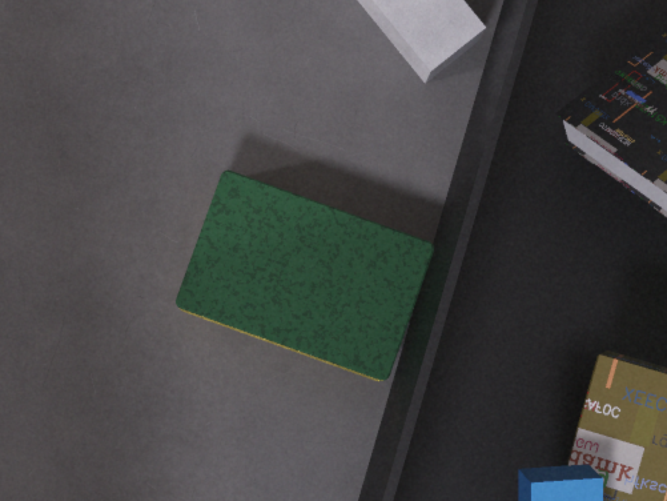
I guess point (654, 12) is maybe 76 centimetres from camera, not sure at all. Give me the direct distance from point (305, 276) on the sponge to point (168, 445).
11.7 centimetres.
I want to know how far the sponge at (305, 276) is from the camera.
90.1 centimetres.
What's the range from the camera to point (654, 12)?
95.5 centimetres.
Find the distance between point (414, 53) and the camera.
92.1 centimetres.
